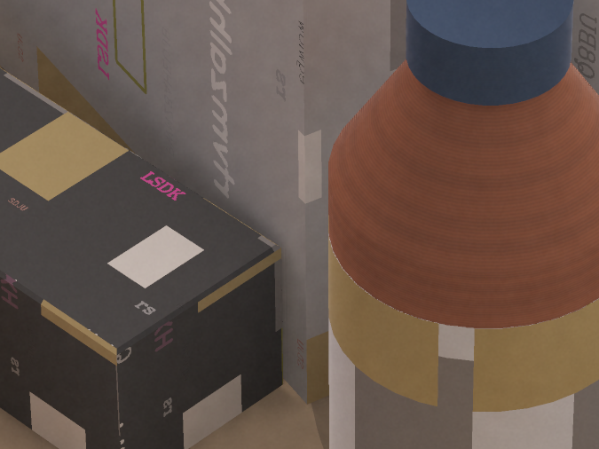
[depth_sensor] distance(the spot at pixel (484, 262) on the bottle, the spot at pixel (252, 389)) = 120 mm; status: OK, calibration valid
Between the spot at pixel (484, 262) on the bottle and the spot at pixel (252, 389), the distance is 120 mm.
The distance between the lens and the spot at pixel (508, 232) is 860 mm.
